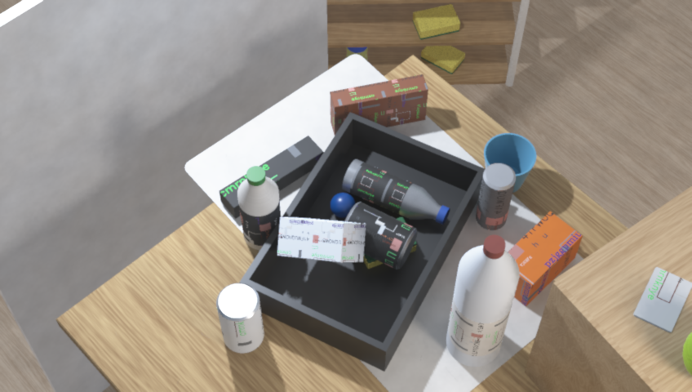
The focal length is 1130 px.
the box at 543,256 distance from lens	182 cm
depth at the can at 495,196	184 cm
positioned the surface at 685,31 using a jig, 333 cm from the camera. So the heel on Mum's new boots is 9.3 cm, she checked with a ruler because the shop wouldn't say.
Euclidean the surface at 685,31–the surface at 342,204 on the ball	181 cm
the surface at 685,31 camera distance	333 cm
